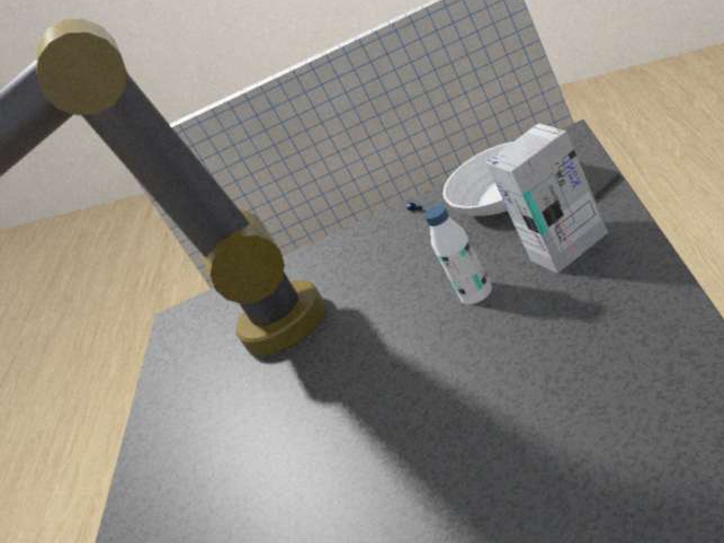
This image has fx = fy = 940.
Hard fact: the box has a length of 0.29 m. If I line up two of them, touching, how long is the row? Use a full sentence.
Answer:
That comes to 0.58 m.
